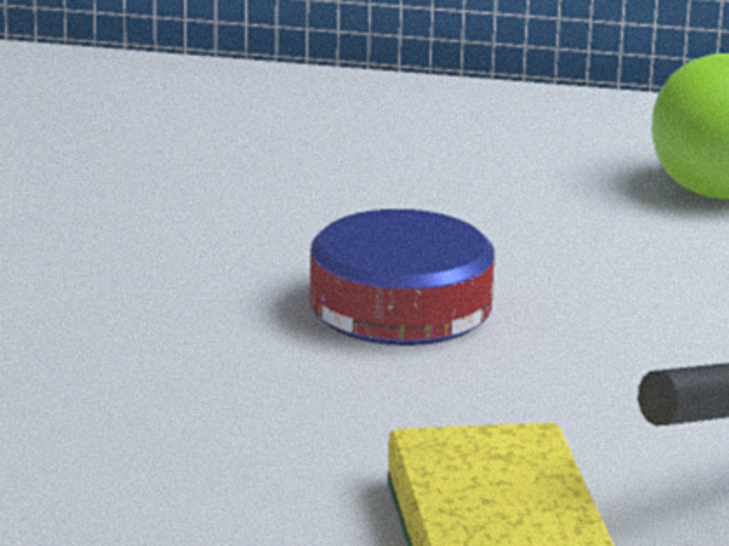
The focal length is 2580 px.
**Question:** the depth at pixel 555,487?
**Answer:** Depth: 994 mm.

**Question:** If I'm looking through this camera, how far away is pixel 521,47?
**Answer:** It's roughly 1516 mm from the lens.

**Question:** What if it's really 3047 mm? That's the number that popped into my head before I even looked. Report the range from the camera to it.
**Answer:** Somewhere near 1516 mm.

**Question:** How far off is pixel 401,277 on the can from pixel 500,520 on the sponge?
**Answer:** Around 202 mm, point to point.

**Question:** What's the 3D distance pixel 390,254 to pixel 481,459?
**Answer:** That's roughly 178 mm.

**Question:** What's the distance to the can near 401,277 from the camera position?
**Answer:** That's 1147 mm.

